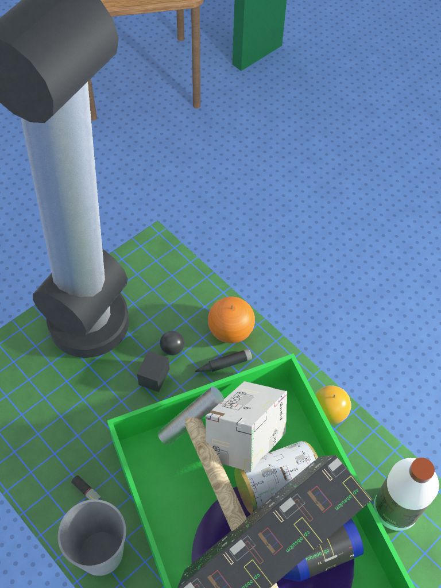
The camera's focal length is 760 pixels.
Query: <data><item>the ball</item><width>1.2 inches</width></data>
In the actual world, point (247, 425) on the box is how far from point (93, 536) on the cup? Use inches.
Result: 8.8 inches
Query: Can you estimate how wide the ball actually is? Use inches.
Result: 1.2 inches
